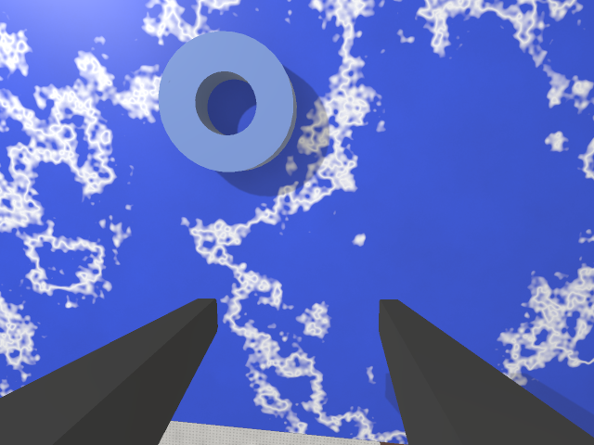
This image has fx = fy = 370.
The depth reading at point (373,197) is 21.2 cm.
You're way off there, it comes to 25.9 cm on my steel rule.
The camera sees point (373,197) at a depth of 25.9 cm.
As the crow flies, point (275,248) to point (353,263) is 5.9 cm.
